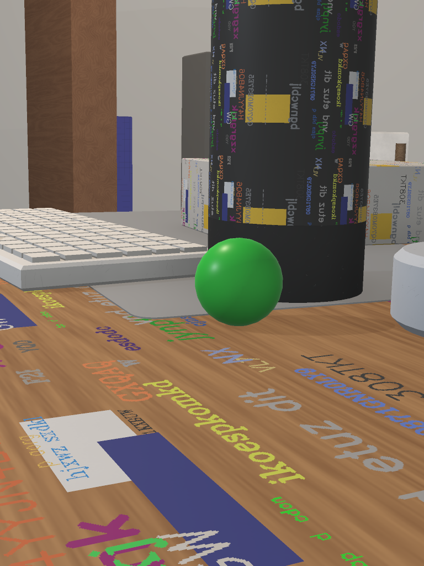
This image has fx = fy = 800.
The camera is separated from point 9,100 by 421 cm.
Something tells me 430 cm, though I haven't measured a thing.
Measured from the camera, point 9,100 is 421 cm away.
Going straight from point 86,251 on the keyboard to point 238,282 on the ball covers 15 cm.
